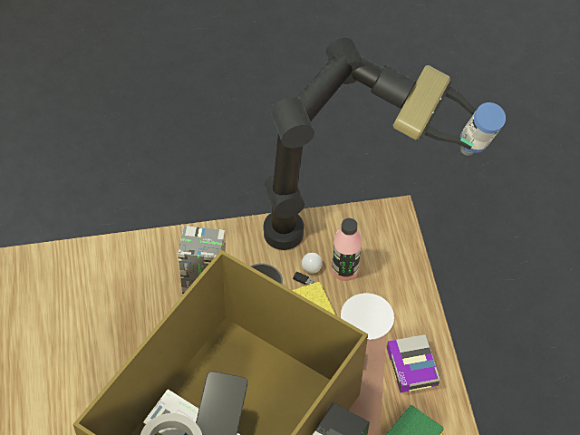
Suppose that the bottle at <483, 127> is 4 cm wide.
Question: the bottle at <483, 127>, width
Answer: 4 cm

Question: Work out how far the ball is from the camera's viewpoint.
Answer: 165 cm

